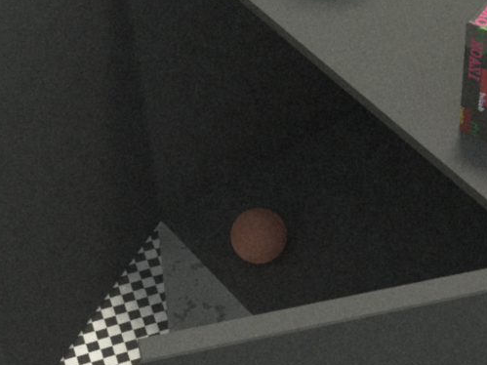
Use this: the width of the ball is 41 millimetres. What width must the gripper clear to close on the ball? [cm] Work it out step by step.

True size = 4.1 cm (your figure)
So the width is 4.1 cm.
